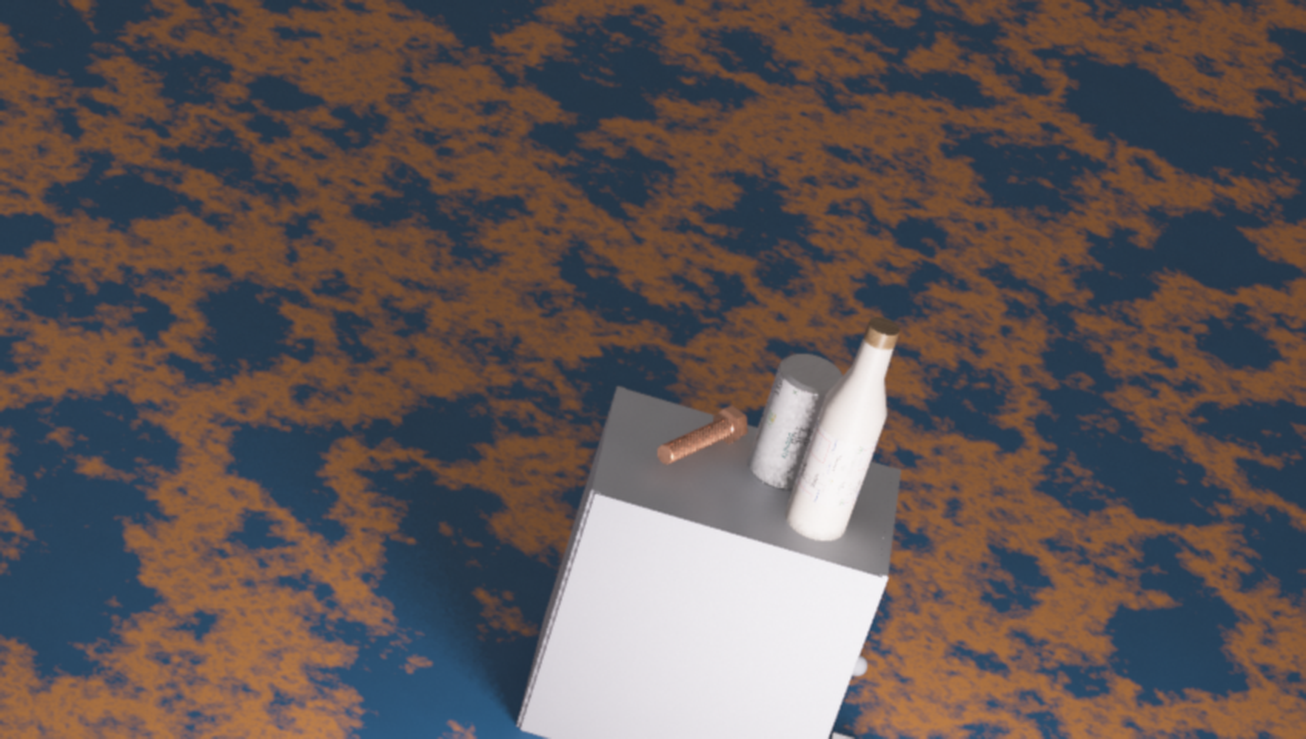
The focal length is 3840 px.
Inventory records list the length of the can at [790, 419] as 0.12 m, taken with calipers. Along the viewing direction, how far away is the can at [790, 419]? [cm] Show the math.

Actual size = 12.0 cm (your figure)
Opposite edges: (762, 482), (816, 357)
Apparent size = sqrt((816 - 762)^2 + (482 - 357)^2) = 136 px
Distance = focal length * actual size / apparent size = 3840 * 12.0 / 136 = 338.8 cm
